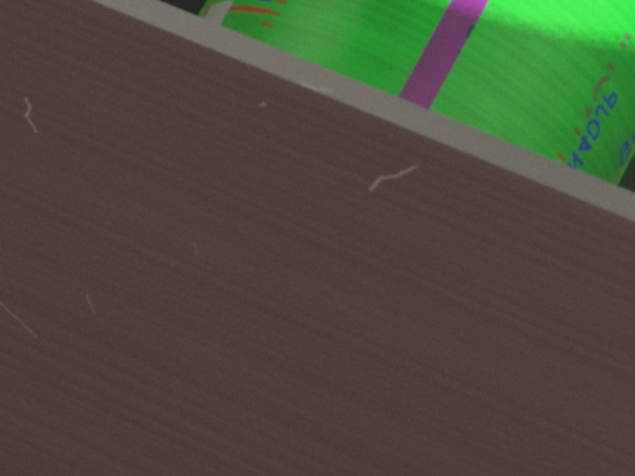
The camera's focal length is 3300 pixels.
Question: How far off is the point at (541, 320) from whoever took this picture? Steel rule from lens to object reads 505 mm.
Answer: 505 mm.

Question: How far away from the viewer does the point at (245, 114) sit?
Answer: 506 mm.

